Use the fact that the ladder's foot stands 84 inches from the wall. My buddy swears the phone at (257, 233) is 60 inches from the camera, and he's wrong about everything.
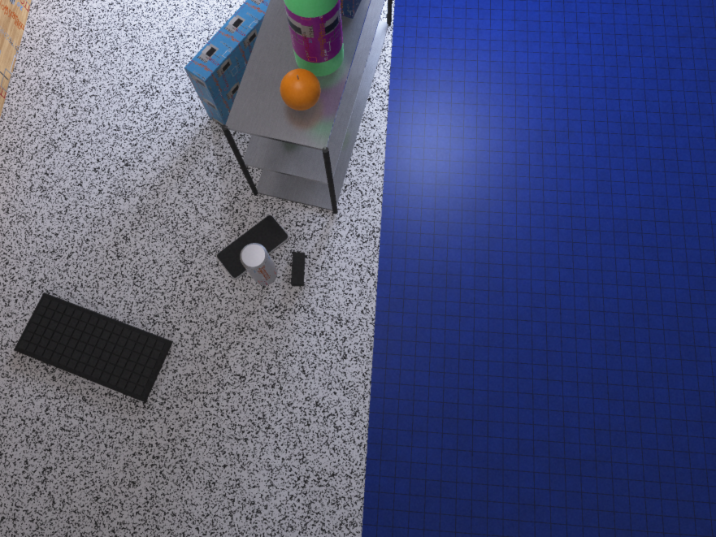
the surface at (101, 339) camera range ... 48 inches.
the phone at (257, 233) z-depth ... 50 inches.
